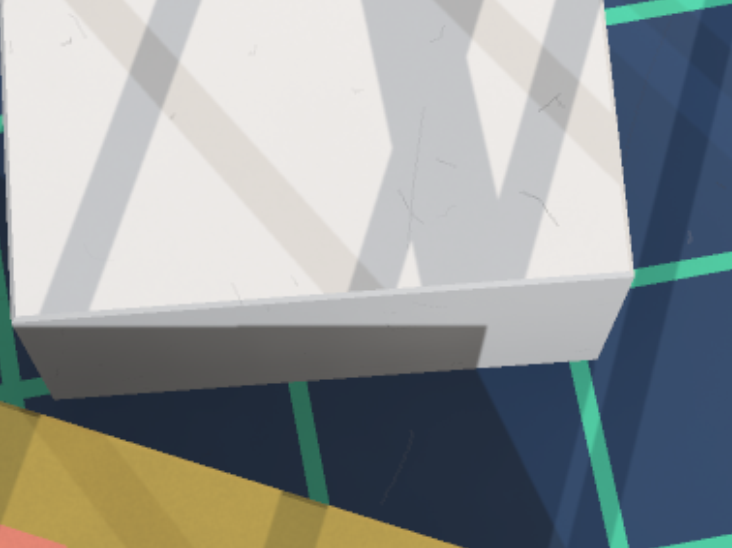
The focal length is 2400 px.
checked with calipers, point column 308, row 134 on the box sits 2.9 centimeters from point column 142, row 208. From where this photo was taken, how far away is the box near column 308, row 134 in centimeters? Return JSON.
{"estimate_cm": 38.3}
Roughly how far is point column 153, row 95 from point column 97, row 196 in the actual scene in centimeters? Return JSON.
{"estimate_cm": 1.9}
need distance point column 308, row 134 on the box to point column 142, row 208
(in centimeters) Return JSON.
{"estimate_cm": 2.9}
